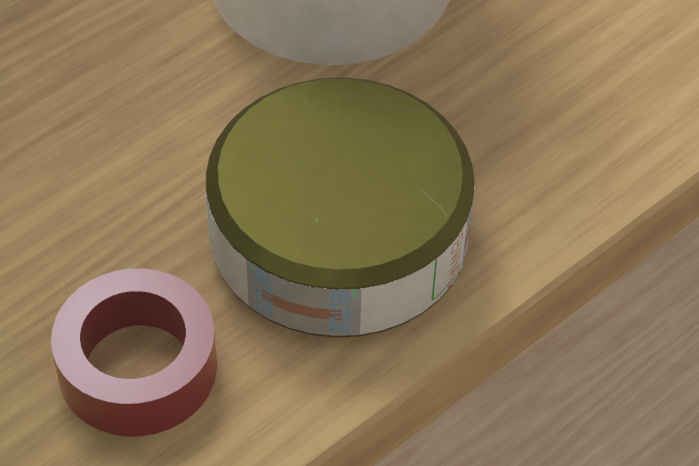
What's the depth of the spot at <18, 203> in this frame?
About 59.8 centimeters from the camera.
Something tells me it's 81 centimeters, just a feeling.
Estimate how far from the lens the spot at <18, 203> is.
I'd say 59.8 centimeters.
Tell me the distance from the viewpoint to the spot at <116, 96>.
It's about 62.7 centimeters away.
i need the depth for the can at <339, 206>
Roughly 55.5 centimeters from the viewpoint.
